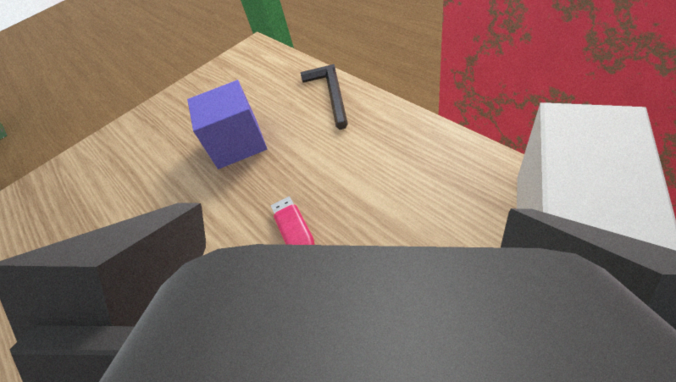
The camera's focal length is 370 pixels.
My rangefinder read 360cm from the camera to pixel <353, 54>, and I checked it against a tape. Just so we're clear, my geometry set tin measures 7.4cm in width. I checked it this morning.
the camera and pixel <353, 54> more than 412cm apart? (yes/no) no
